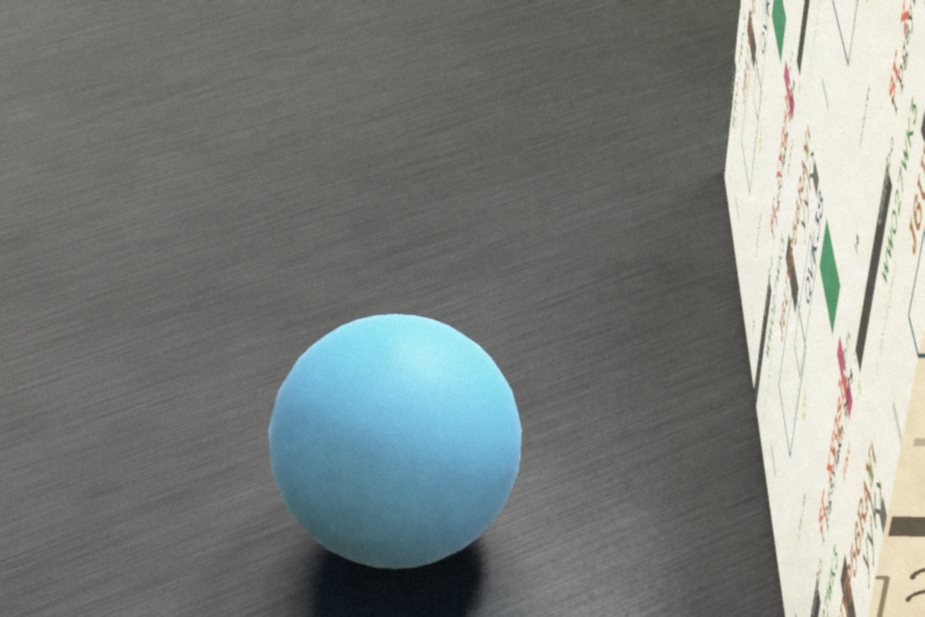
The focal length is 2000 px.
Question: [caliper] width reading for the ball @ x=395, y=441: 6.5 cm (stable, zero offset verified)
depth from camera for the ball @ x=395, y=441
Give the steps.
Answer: True size = 6.5 cm (as stated)
Opposite edges: (270, 450), (520, 432)
Size in the image = sqrt((520 - 270)^2 + (450 - 432)^2) = 251 px
Depth = focal length * true size / size in the image = 2000 * 6.5 / 251 = 51.8 cm
